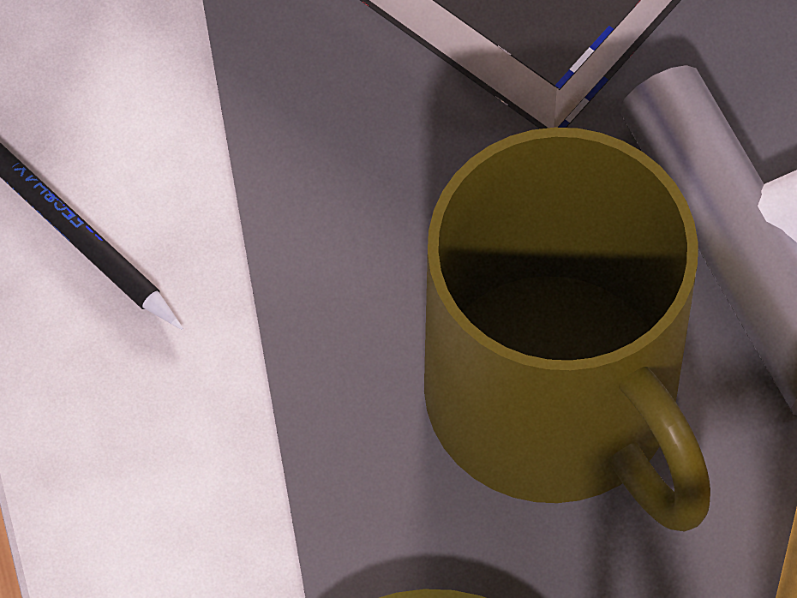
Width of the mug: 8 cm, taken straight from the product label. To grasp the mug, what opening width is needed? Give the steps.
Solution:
Physical size = 8.0 cm (as stated)
No estimate is needed, so the answer is 8.0 cm.
